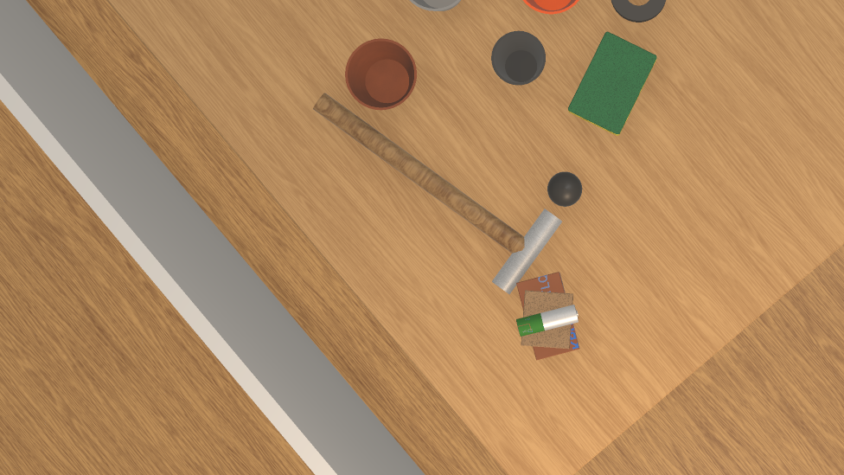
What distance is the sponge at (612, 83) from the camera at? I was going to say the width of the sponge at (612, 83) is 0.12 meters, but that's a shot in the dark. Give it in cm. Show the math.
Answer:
Actual span ≈ 7.0 cm
Edge pixels: (586, 70), (637, 96)
Apparent span = √((637 - 586)² + (96 - 70)²) = 57 px
Focal length ≈ 2730 px
Depth = focal length · actual span / apparent span = 2730 · 7.0 / 57 = 335.3 cm
